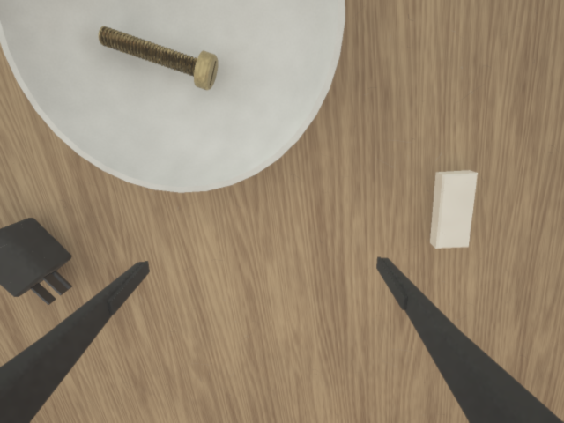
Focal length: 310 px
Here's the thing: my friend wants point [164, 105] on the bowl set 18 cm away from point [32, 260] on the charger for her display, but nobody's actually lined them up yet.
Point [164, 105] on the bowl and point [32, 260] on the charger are 13 cm apart.
